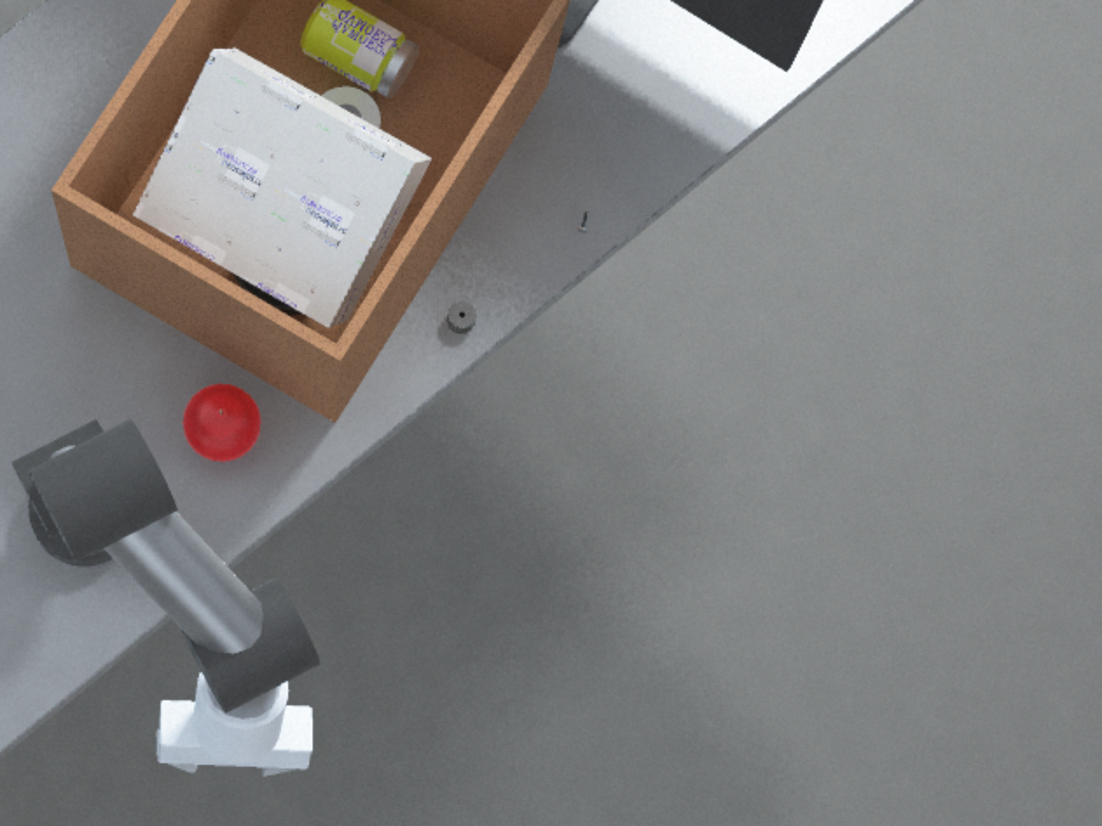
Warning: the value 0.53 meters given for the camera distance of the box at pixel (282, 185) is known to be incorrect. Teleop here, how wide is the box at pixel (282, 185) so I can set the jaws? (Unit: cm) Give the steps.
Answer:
Depth ≈ 239.1 cm
Opposite edges: (175, 128), (385, 246)
Size in pixels = sqrt((385 - 175)^2 + (246 - 128)^2) = 241 px
Focal length ≈ 2680 px
Physical size = depth * size in pixels / focal length = 239.1 * 241 / 2680 = 21.5 cm
